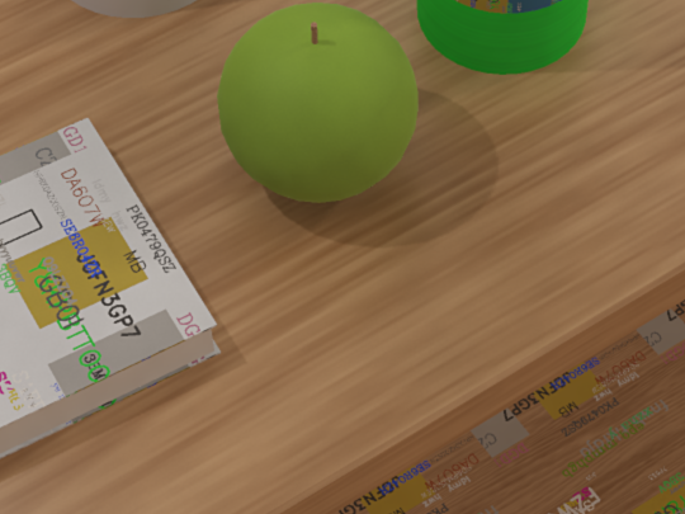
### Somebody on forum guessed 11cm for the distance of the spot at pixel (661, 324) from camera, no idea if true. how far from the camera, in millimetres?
about 1501 mm

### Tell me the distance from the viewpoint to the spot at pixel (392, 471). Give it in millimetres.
about 755 mm

